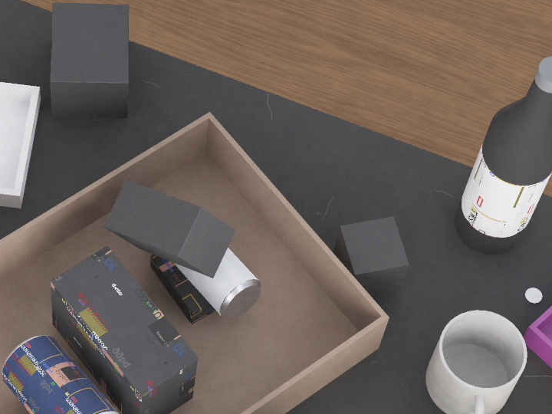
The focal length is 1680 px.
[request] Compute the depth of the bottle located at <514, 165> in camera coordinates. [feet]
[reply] 5.5 ft
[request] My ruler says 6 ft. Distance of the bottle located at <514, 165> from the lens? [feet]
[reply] 6 ft
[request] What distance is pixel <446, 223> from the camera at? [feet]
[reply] 6.6 ft
